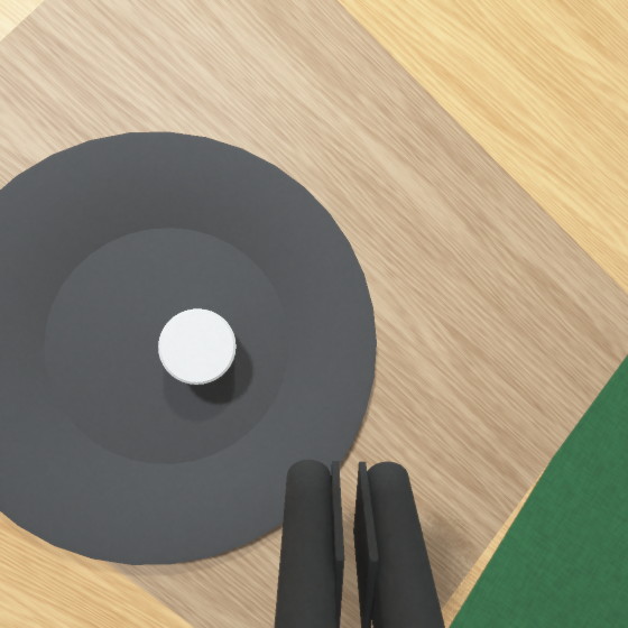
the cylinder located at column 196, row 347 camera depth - 22.9 cm
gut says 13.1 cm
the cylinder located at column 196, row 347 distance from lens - 22.9 cm
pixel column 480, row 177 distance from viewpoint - 30.3 cm
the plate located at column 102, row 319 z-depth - 25.6 cm
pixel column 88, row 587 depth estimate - 25.7 cm
